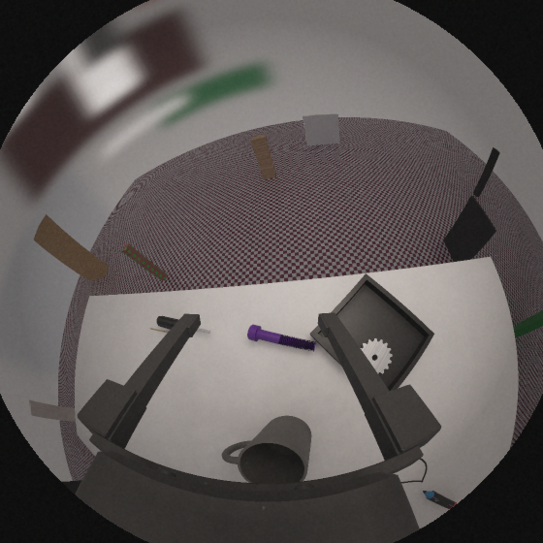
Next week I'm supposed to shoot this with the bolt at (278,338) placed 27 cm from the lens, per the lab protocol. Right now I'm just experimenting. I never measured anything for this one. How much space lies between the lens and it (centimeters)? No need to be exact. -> 25
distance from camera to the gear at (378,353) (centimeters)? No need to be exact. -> 21
